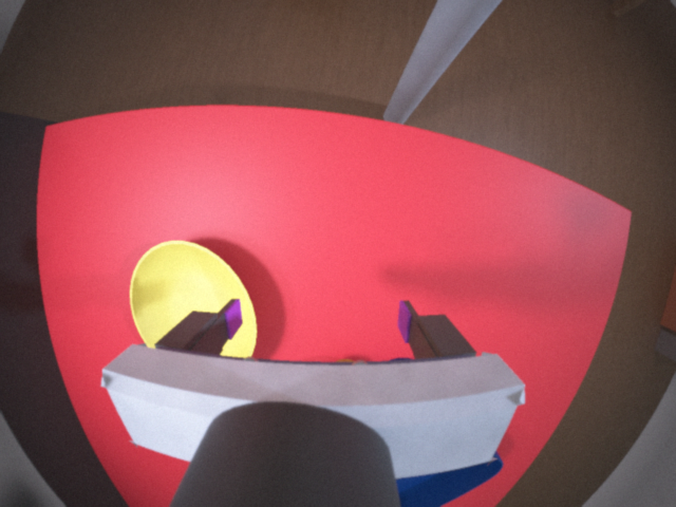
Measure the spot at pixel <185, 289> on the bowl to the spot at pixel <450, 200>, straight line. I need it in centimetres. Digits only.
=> 30.4
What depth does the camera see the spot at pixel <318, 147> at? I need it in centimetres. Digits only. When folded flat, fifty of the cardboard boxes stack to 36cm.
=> 25.7
